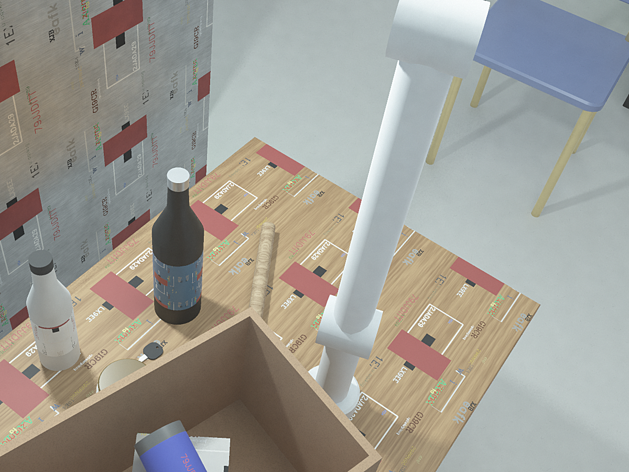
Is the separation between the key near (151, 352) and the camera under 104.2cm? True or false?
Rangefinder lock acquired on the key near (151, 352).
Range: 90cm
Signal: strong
true
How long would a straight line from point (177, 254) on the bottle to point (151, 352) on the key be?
roughly 13.9cm
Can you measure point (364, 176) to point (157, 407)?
roughly 116.8cm
